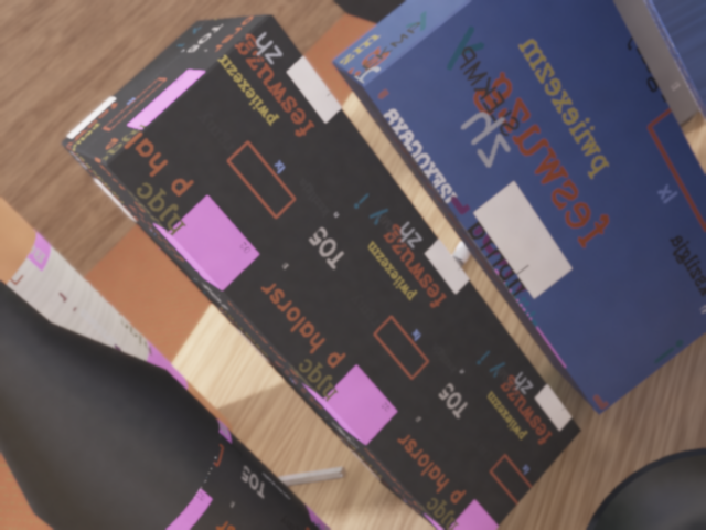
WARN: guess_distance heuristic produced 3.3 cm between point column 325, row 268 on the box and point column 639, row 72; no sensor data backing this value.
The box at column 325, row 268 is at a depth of 30.5 cm.
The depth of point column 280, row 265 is 29.7 cm.
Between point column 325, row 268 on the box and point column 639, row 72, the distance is 12.7 cm.
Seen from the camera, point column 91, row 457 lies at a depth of 27.2 cm.
